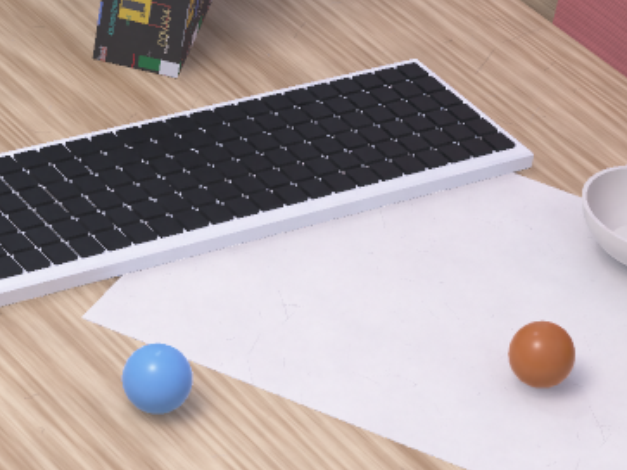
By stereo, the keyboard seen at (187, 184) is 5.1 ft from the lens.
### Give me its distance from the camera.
5.1 ft

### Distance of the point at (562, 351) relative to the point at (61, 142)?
Approximately 1 ft

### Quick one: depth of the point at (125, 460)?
Approximately 4.5 ft

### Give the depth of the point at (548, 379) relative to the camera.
Approximately 4.8 ft

